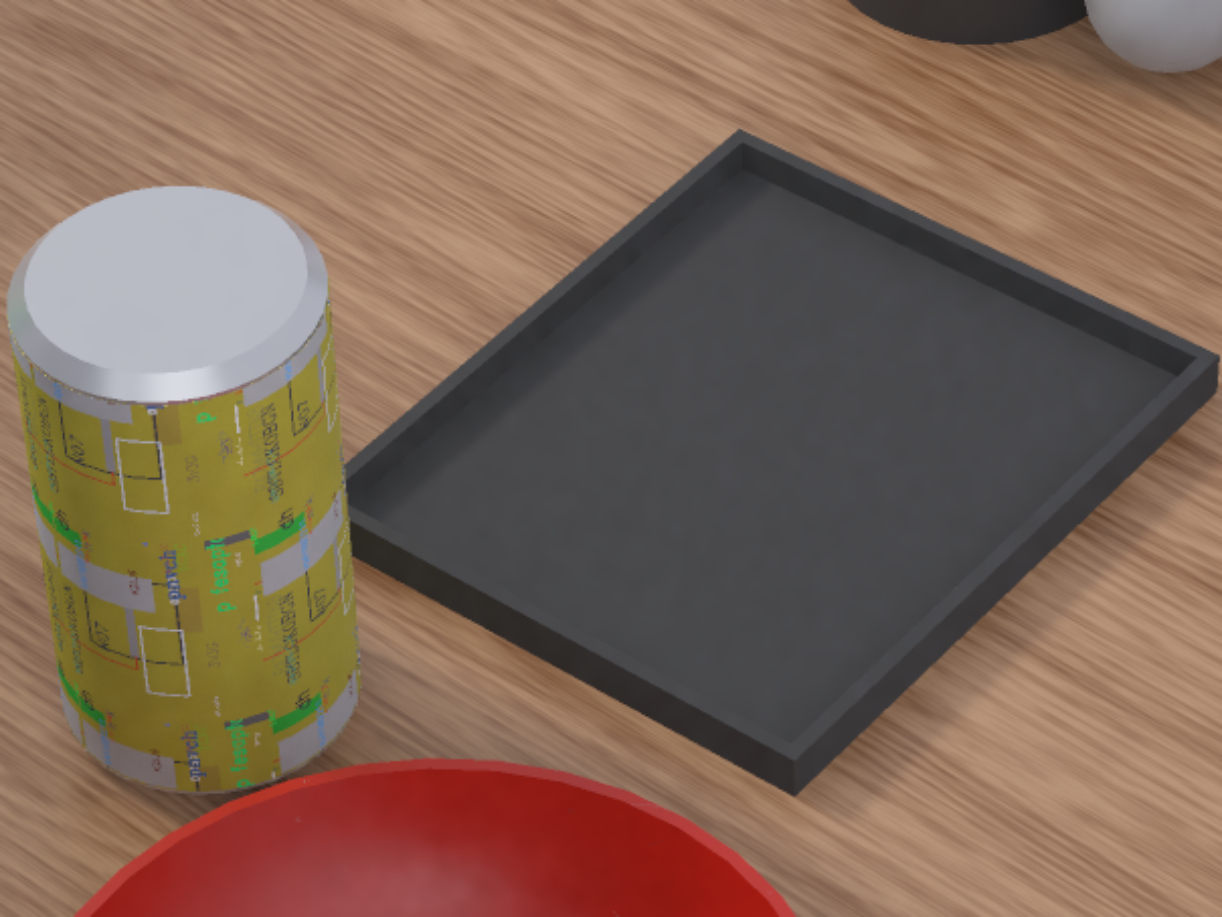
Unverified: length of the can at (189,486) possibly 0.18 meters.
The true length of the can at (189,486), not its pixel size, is 0.13 meters.
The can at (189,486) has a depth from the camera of 1.08 meters.
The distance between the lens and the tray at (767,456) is 1.2 meters.
